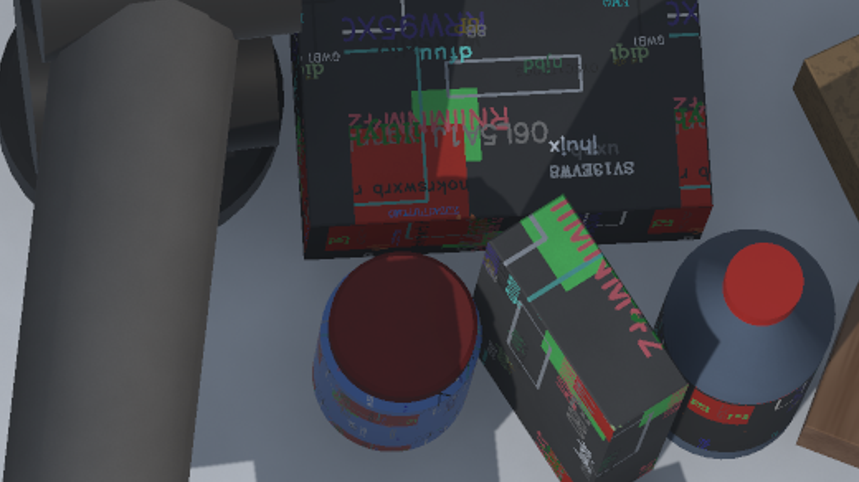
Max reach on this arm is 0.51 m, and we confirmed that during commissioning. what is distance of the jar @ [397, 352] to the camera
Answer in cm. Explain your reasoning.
Physical size ~ 6.1 cm
Opposite edges: (320, 336), (474, 367)
Size in the image = sqrt((474 - 320)**2 + (367 - 336)**2) = 157 px
Focal length ~ 8650 px
Distance = focal length * physical size / size in the image = 8650 * 6.1 / 157 = 336.1 cm
